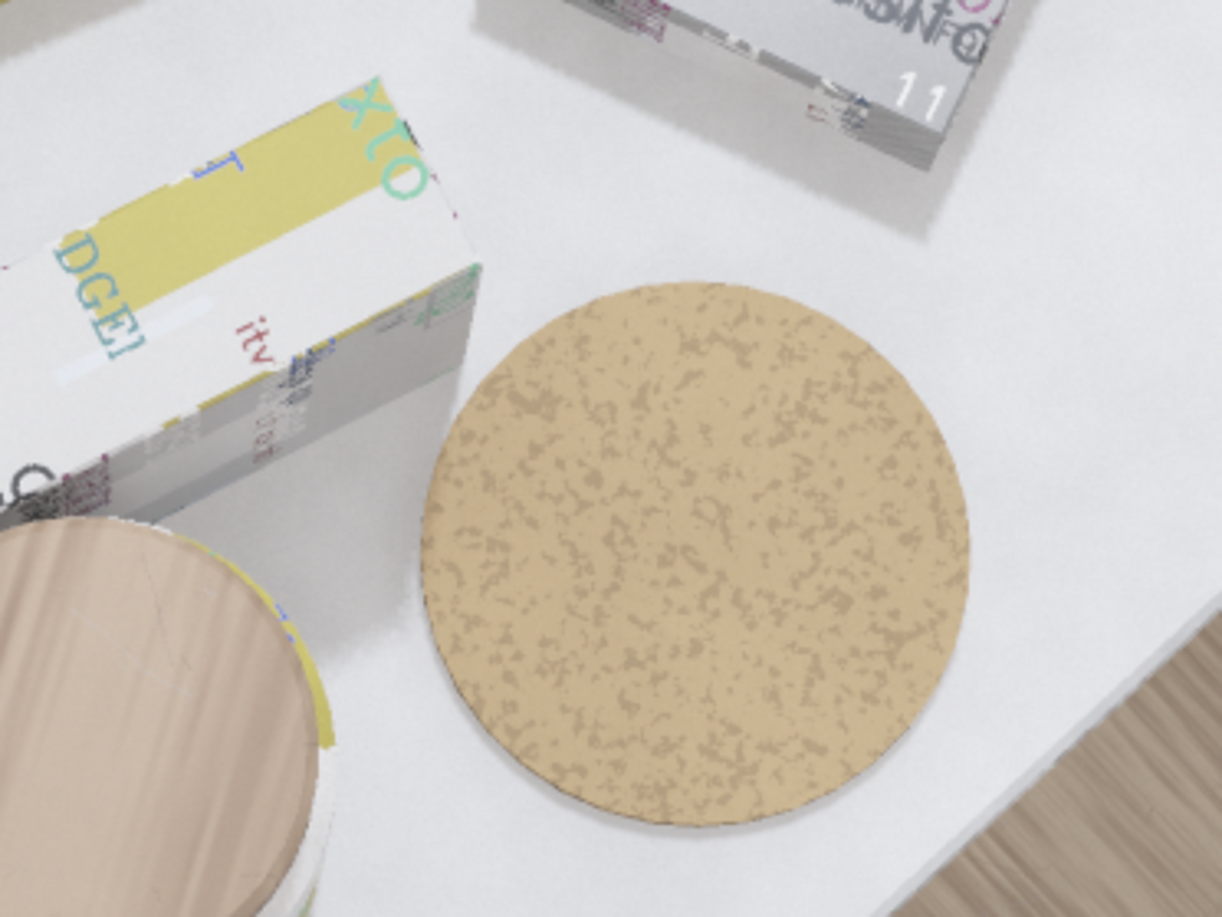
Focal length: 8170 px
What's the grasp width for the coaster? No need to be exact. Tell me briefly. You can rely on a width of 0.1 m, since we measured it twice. 0.1 m
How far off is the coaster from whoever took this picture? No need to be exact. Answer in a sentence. The camera is 1.5 m from the coaster.
